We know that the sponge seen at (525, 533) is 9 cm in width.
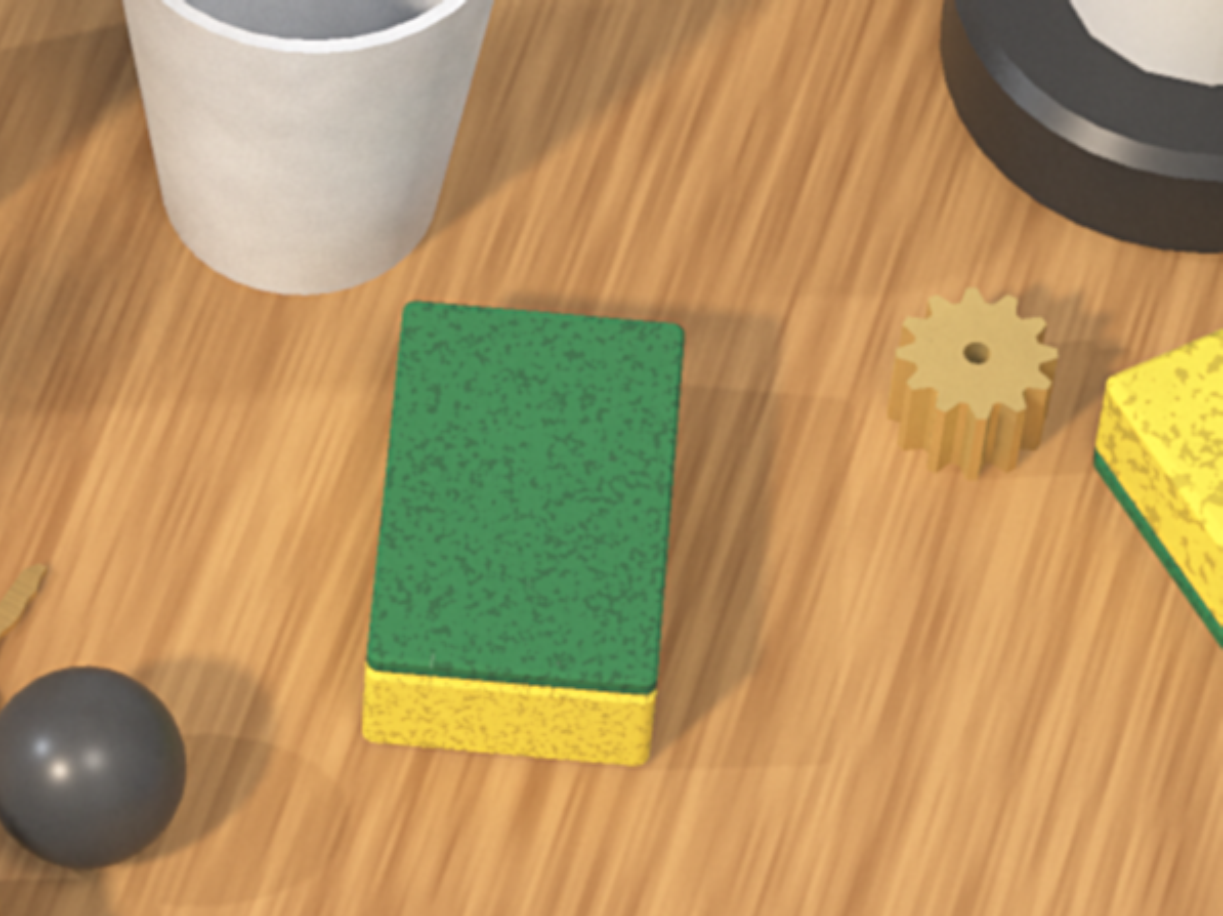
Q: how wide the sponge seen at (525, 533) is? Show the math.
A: True size ~ 9.0 cm (from the question)
Answer: 9.0 cm
